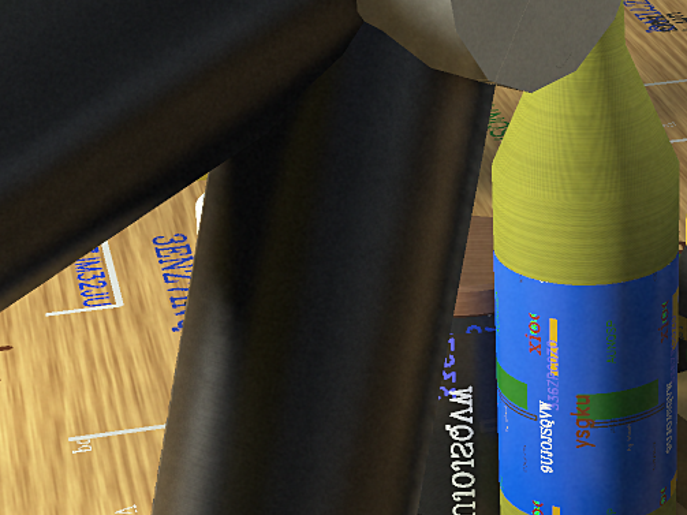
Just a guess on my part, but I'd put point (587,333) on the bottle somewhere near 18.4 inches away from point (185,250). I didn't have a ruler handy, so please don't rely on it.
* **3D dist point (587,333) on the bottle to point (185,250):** 18 inches
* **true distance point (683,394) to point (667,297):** 5 inches
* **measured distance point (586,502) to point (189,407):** 15.6 inches
